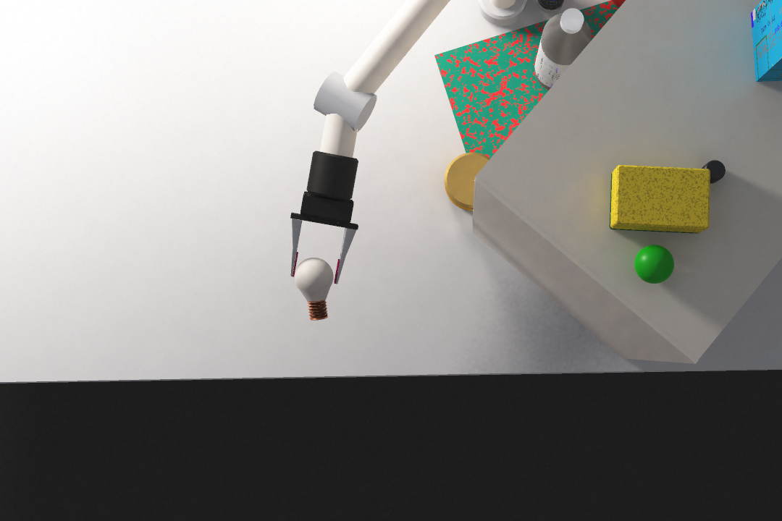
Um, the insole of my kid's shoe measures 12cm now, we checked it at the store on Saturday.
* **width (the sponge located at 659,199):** 6.5cm.
